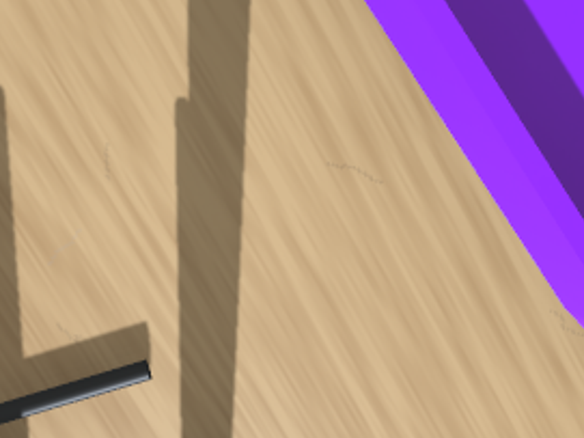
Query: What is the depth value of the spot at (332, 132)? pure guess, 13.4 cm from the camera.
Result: 9.9 cm
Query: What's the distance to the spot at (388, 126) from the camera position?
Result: 10 cm
